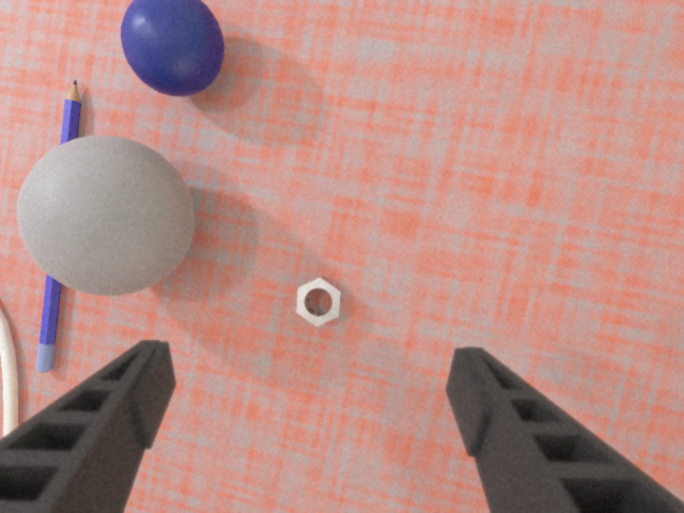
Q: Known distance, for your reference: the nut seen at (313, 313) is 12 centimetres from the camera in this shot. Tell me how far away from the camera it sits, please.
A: 12 centimetres
